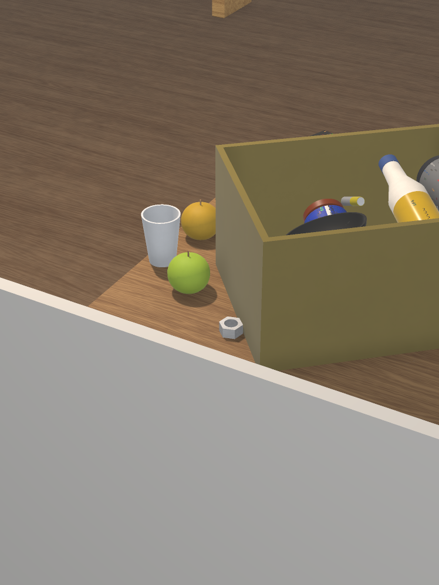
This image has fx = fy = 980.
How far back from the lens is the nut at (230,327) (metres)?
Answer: Roughly 1.48 m.
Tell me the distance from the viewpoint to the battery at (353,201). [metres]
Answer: Roughly 1.51 m.
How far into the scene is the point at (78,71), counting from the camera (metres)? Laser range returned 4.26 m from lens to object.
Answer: 4.26 m.
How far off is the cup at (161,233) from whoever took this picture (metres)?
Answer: Roughly 1.69 m.
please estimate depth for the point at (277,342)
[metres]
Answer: Roughly 1.46 m.
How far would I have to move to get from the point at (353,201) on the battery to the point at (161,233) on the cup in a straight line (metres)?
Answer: Roughly 0.33 m.
